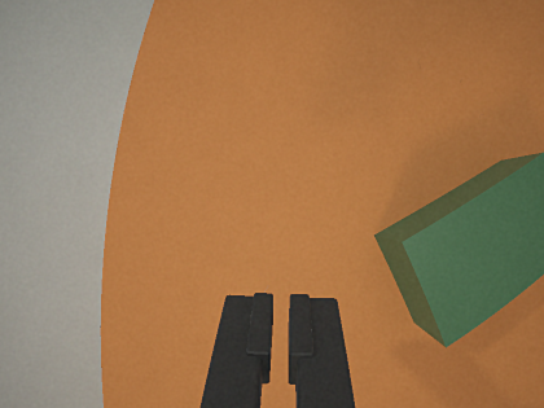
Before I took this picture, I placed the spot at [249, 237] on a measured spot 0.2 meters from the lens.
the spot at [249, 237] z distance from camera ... 0.2 meters.
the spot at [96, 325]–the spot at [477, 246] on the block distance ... 1.193 meters.
